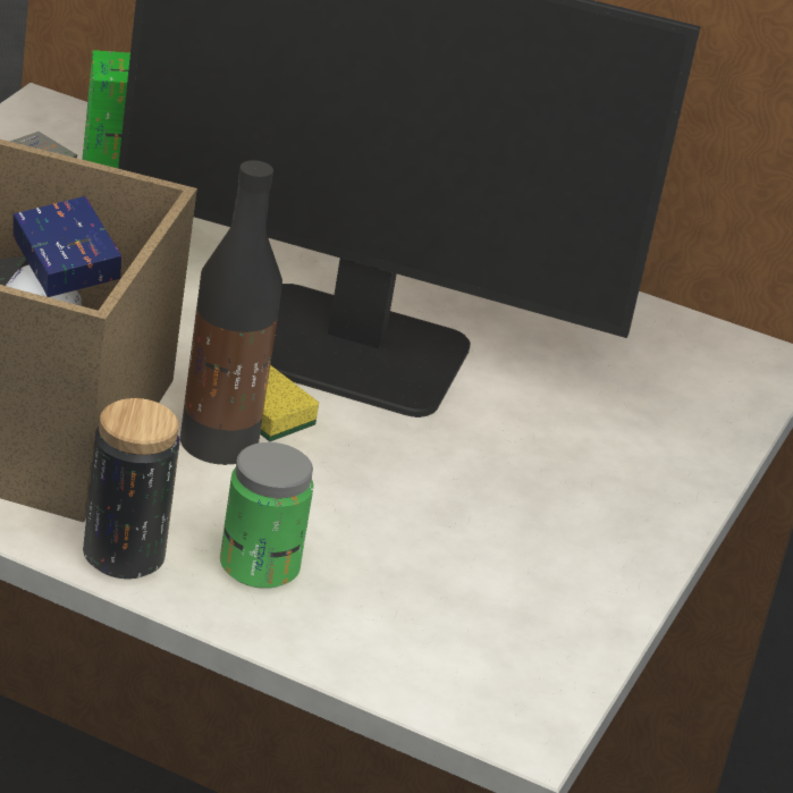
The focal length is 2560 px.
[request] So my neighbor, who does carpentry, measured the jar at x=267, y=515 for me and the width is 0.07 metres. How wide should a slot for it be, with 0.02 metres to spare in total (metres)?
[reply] 0.09 metres.
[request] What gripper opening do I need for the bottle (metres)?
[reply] 0.07 metres.
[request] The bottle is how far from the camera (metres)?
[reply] 2.3 metres.
